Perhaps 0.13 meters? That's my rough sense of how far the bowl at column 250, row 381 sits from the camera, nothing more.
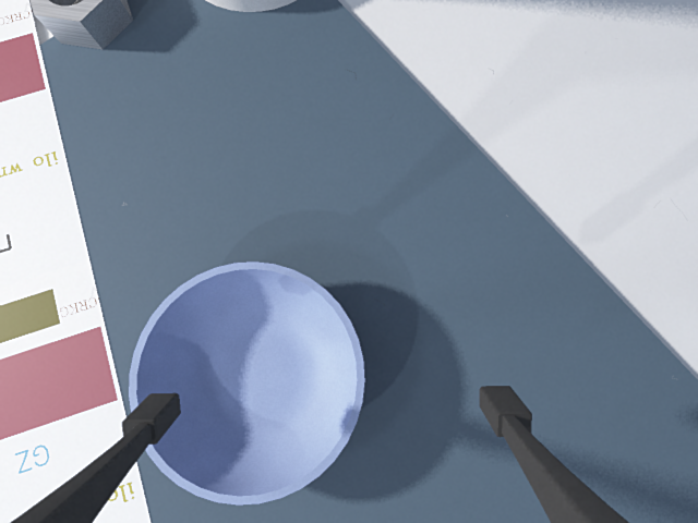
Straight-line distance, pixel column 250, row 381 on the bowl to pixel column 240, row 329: 0.023 meters.
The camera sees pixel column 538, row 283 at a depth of 0.207 meters.
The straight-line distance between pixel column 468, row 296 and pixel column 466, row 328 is 0.014 meters.
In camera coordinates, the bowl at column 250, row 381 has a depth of 0.195 meters.
